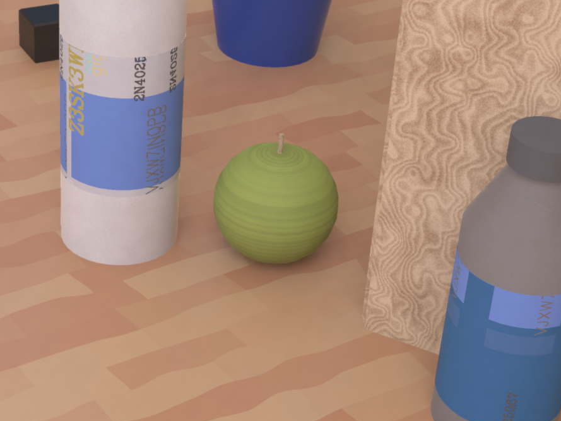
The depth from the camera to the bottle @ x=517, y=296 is 564 mm.
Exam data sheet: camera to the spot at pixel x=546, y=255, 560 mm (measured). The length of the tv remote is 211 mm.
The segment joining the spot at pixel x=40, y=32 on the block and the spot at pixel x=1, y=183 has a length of 150 mm.
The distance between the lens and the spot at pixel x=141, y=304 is 688 mm.
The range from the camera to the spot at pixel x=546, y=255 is 560 mm.
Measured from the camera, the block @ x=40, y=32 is 888 mm away.
